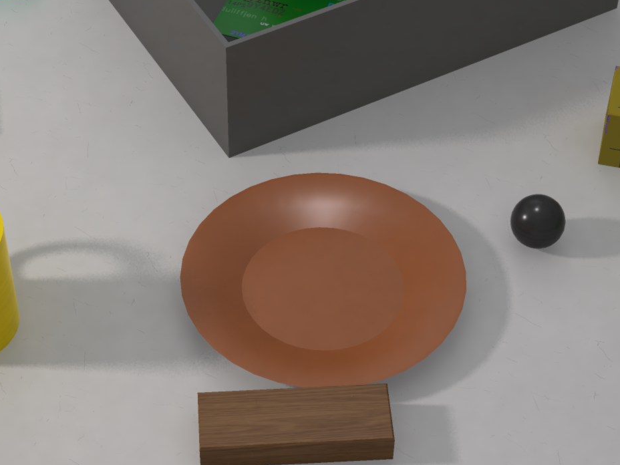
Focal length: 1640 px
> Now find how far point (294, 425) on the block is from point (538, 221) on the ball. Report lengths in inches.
10.4 inches
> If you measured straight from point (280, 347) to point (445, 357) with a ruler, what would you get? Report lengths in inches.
4.8 inches
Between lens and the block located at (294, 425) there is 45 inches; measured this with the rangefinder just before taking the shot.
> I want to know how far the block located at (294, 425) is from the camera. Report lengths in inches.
45 inches
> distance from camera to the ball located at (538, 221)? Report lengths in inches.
49.7 inches
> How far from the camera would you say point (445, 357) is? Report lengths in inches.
48 inches
